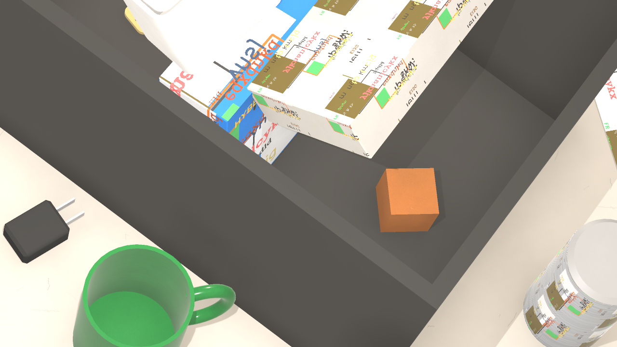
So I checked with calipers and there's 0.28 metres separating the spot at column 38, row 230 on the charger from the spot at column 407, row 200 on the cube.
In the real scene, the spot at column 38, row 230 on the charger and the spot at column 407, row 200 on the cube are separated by 0.28 metres, point to point.
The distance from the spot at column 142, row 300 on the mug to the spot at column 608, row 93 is 1.08 metres.
